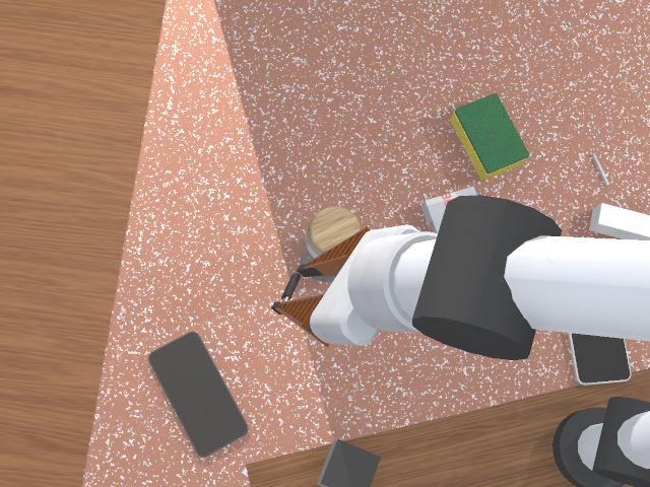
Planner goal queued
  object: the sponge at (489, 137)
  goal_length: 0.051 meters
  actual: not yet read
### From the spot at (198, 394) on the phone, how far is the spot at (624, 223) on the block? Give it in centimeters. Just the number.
61

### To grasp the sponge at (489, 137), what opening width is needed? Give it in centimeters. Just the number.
7.4

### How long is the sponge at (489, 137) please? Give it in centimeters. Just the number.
10.5

